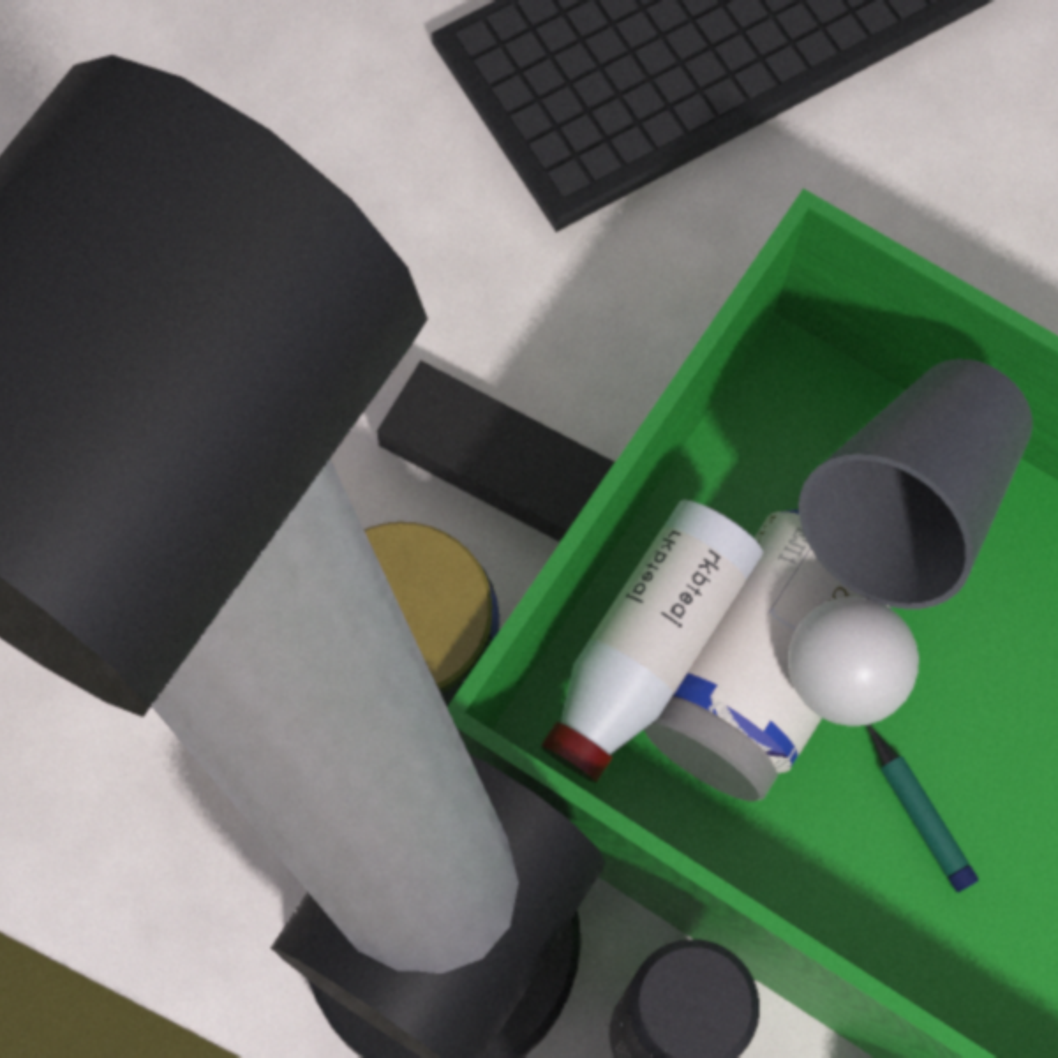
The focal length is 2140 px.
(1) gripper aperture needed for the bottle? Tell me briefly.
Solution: Probably around 44 mm.
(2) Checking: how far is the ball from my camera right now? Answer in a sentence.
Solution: It's about 917 mm away.
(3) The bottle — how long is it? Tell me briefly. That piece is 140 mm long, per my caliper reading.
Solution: 140 mm end to end.
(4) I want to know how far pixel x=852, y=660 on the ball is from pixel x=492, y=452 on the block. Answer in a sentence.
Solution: I get 240 mm.
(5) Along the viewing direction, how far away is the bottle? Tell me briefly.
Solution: Depth: 1016 mm.
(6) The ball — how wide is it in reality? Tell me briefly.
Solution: 59 mm
